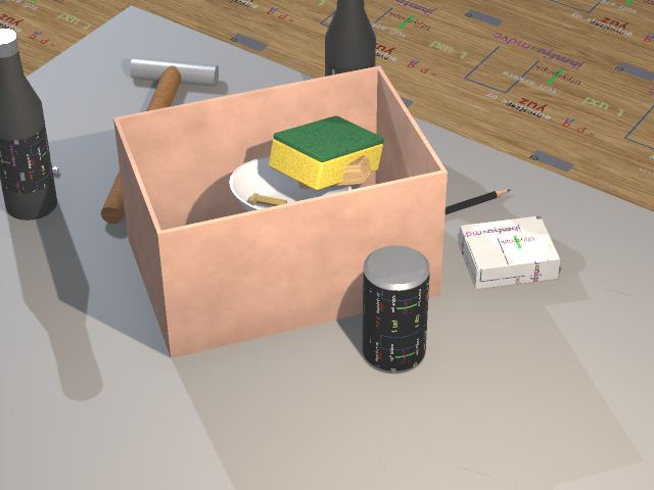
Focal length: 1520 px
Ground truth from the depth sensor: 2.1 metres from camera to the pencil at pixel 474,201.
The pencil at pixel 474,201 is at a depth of 2.1 metres.
